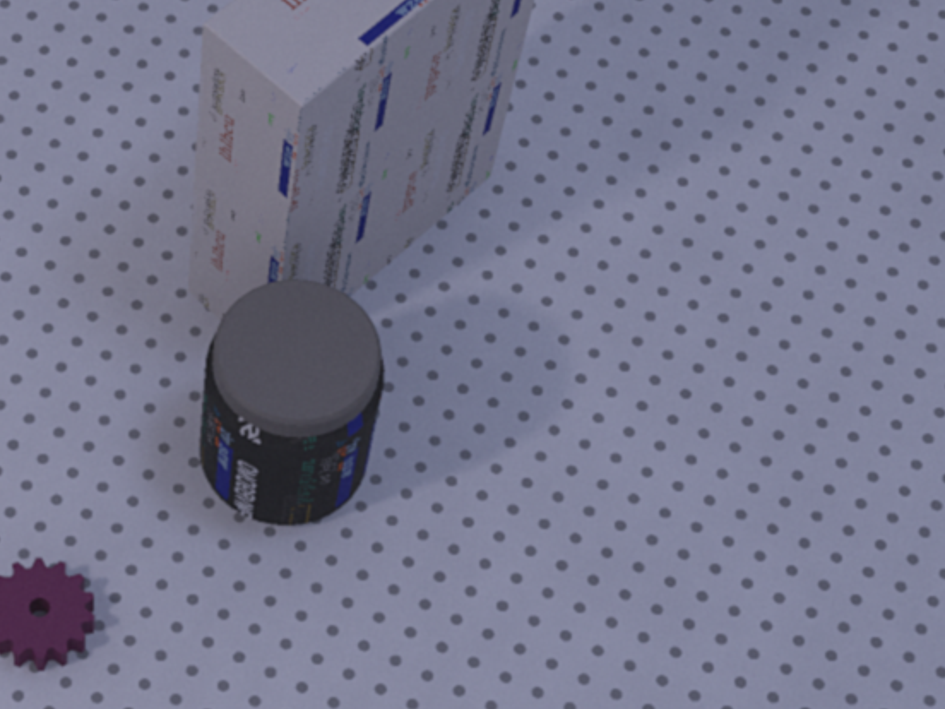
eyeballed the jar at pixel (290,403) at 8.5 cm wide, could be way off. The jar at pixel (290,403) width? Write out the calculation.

Distance ≈ 111.9 cm
Edges: (204, 385), (375, 419)
Span in pixels = √((375 − 204)² + (419 − 385)²) = 174 px
Focal length ≈ 2440 px
Actual span = distance × span in pixels / focal length = 111.9 × 174 / 2440 = 8.0 cm
